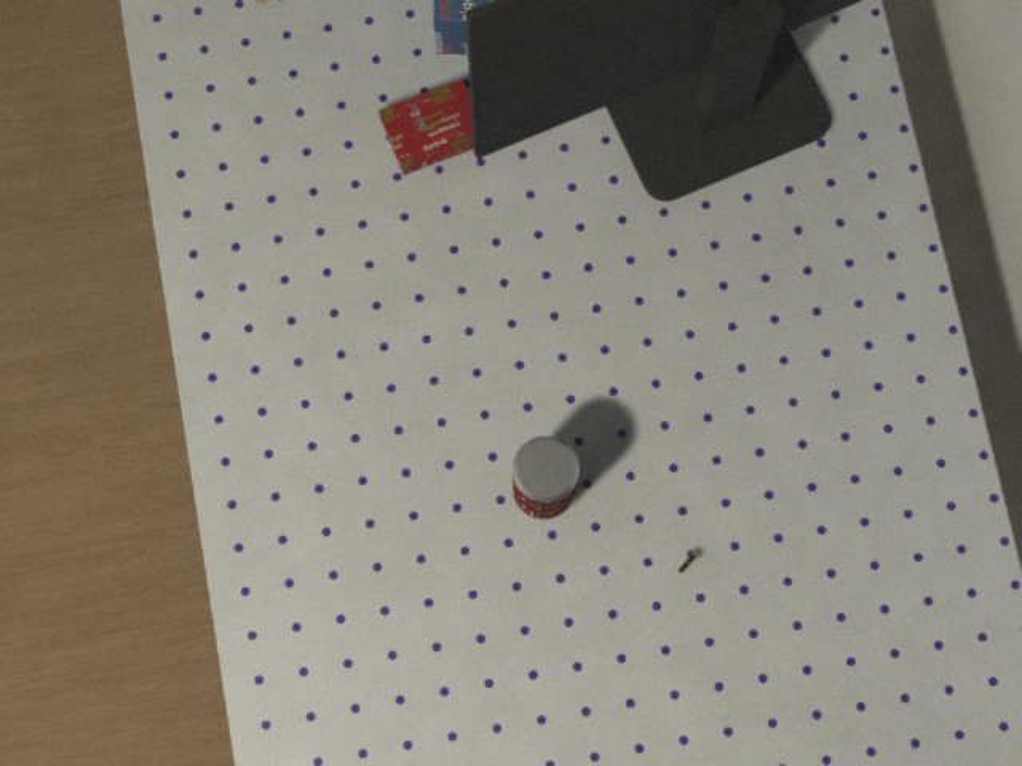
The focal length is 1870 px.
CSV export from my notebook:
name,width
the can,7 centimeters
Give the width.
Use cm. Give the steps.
Real size ≈ 7.0 cm, as given
So the width is 7.0 cm.
